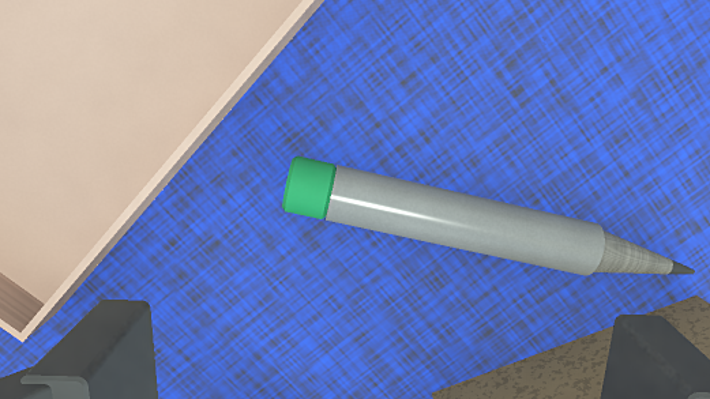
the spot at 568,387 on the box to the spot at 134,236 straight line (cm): 13.5
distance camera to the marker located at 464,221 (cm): 15.1
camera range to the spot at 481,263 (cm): 17.1
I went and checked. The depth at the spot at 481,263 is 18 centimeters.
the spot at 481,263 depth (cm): 18
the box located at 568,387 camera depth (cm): 16.6
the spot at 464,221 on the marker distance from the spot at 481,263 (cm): 2.7
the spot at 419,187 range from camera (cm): 16.2
